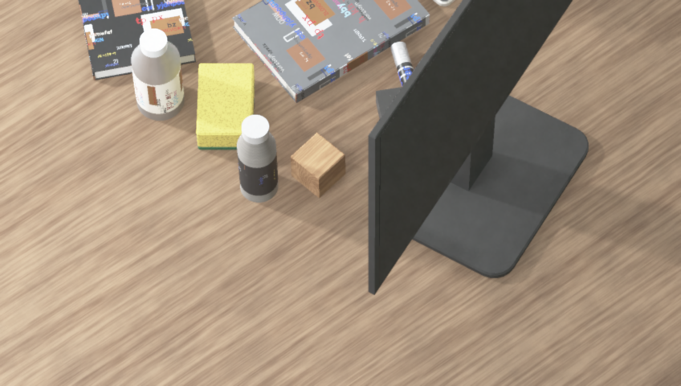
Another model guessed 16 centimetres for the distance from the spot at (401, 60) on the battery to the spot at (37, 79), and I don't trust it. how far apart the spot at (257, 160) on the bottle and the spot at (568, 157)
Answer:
36 centimetres
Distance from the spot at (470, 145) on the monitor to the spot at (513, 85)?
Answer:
10 centimetres
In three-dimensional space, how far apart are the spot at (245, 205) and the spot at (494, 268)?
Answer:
29 centimetres
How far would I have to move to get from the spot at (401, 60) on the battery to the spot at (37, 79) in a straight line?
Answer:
42 centimetres
